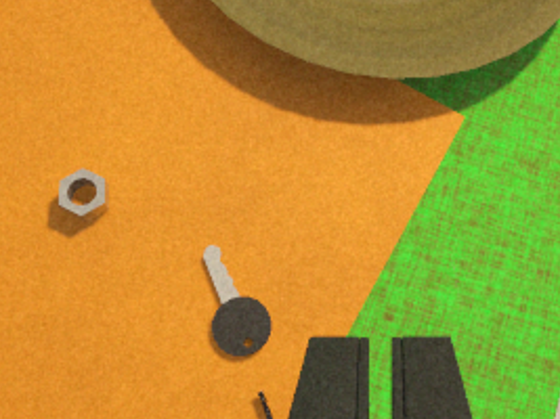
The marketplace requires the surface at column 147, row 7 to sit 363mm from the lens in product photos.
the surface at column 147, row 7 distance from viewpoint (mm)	410
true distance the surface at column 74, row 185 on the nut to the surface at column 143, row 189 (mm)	29
